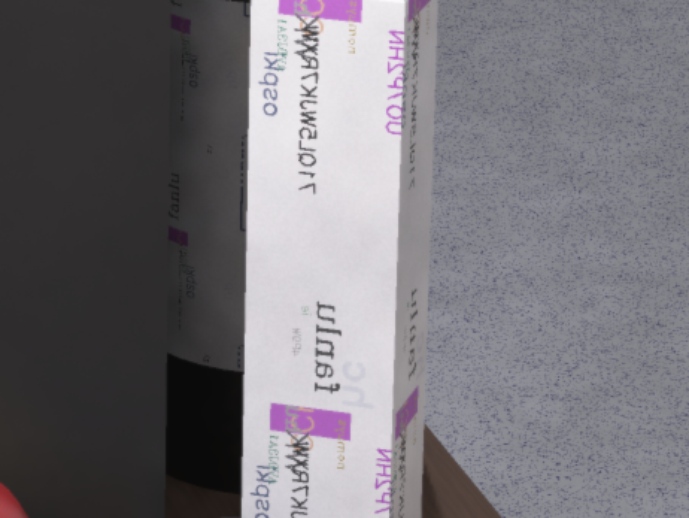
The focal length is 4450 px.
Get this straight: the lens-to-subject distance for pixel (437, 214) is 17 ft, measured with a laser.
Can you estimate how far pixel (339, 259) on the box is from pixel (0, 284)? 0.4 ft.
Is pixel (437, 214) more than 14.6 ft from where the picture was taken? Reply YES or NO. YES.
